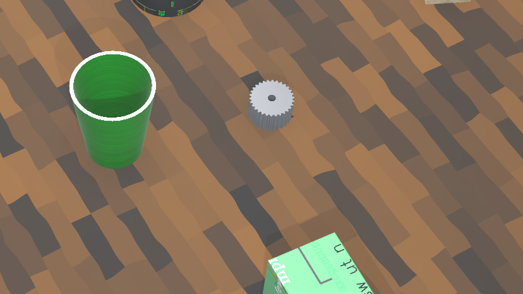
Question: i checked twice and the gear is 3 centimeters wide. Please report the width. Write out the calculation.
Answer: True size ≈ 3.0 cm (from the question)
No estimate is needed, so the answer is 3.0 cm.
